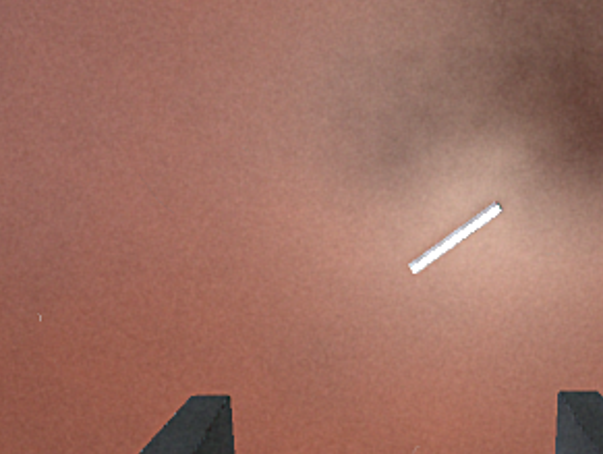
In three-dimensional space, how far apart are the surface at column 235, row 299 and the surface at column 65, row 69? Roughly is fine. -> Around 10 centimetres.
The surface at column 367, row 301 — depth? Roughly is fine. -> Around 23 centimetres.
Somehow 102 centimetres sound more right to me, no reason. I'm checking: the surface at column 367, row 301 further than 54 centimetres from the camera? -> No.
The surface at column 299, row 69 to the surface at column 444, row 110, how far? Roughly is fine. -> Around 5 centimetres.
